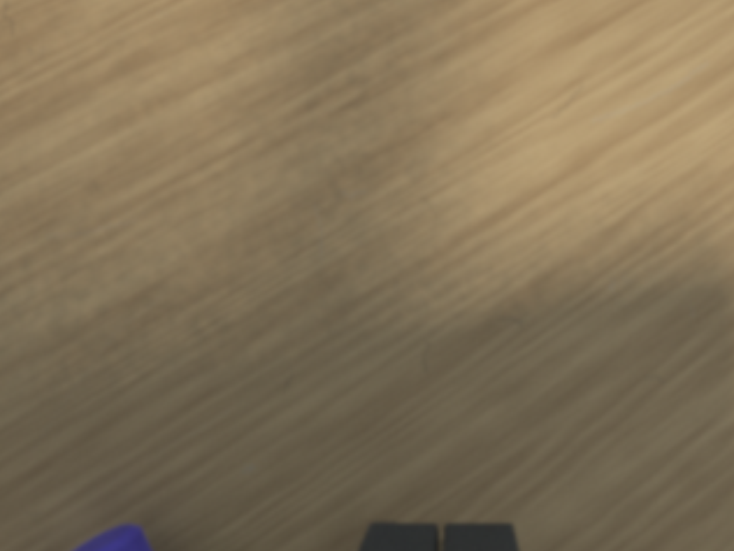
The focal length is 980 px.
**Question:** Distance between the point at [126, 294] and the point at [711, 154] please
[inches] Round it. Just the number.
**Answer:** 4

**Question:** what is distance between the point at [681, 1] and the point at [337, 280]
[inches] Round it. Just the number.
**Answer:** 3

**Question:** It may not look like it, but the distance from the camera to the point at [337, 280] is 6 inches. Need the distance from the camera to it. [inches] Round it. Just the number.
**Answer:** 6

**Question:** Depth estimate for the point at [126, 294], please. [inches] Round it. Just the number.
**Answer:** 6

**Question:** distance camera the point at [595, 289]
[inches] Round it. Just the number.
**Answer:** 6

